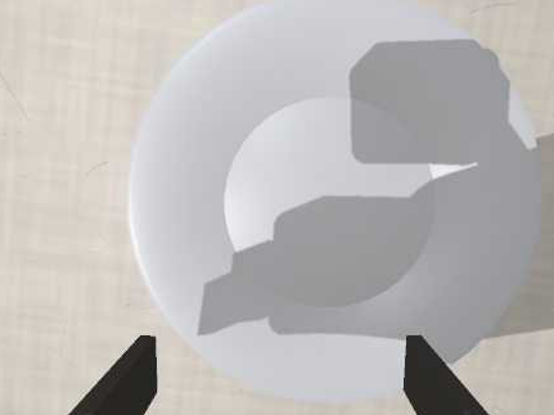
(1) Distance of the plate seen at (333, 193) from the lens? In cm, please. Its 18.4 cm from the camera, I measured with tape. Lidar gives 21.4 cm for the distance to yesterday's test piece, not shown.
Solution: 18.4 cm
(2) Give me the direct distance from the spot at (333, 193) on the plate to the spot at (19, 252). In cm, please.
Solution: 20.6 cm
